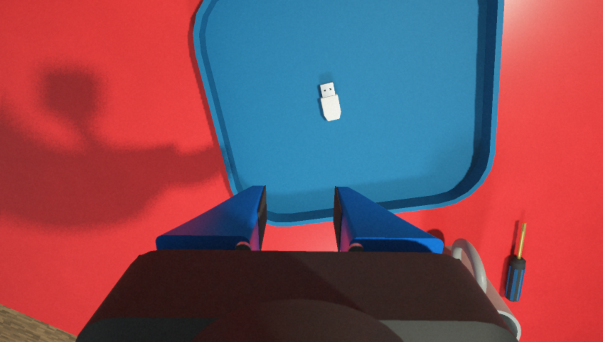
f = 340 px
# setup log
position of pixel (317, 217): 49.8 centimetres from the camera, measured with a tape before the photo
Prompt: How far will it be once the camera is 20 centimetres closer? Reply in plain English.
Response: Going by the figure you gave, it's 29.8 centimetres.

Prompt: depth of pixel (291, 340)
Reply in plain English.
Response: 7.6 centimetres.

